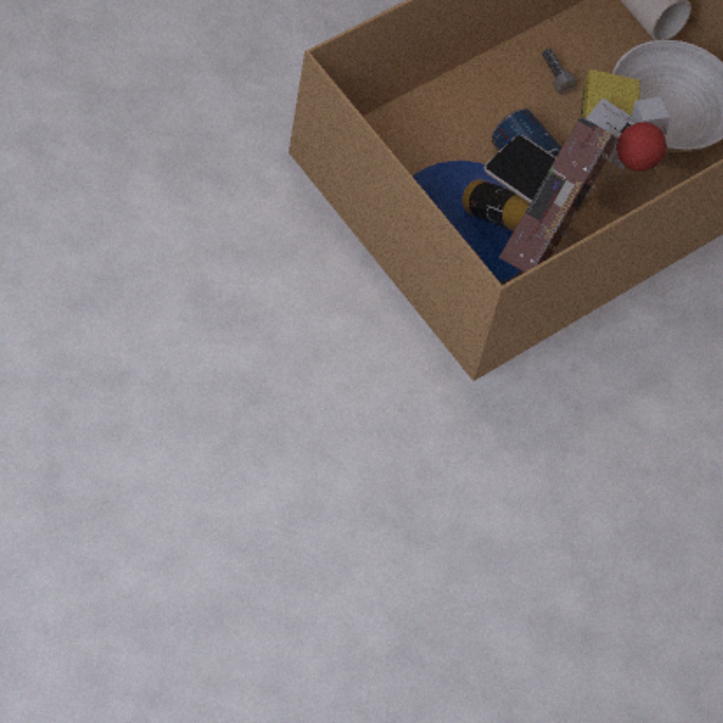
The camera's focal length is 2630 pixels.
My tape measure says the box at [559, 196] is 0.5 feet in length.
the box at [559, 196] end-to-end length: 0.5 feet
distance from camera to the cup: 8.9 feet
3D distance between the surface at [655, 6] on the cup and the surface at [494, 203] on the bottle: 1 foot
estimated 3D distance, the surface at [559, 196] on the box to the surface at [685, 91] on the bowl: 1.1 feet
